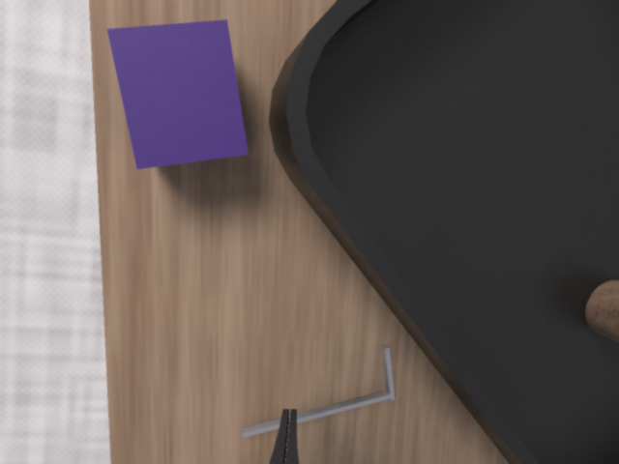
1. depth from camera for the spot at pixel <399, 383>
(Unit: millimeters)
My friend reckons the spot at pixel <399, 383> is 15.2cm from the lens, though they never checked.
It's about 204mm away.
